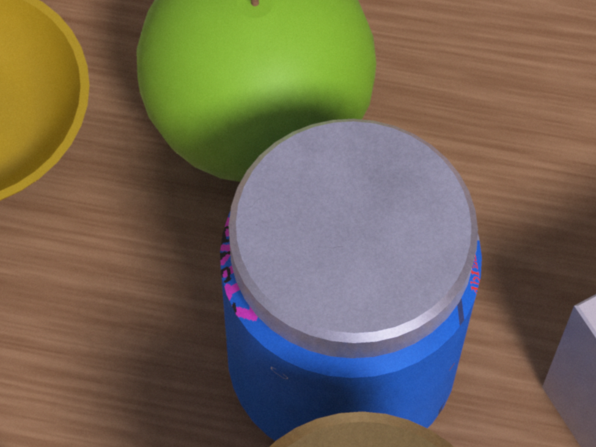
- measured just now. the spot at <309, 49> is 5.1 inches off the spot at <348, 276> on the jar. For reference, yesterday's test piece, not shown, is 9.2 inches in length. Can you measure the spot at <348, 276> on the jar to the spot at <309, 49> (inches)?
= 5.1
